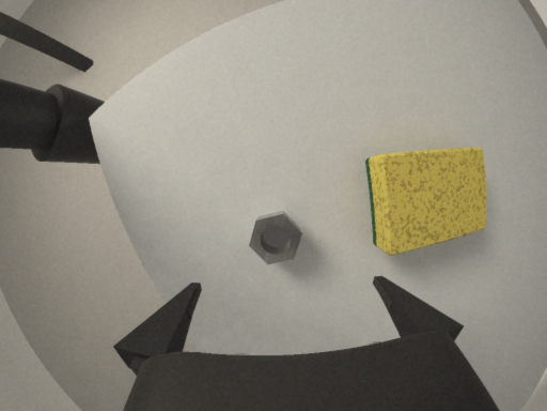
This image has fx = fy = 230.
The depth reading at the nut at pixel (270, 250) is 16 centimeters.
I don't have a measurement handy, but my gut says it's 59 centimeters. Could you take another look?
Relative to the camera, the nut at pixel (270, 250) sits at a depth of 16 centimeters.
